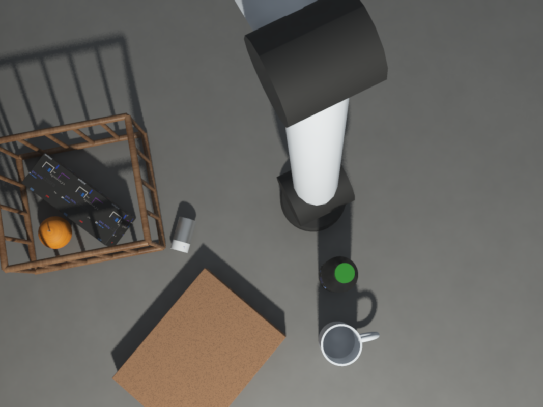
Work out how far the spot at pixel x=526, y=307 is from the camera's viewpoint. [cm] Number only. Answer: 122.9
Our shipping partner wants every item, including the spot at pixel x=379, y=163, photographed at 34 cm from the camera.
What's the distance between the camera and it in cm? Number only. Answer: 126.9
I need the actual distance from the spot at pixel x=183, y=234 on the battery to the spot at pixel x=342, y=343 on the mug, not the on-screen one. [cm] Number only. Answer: 35.2
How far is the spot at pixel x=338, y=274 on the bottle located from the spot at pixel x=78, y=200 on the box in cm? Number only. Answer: 50.1
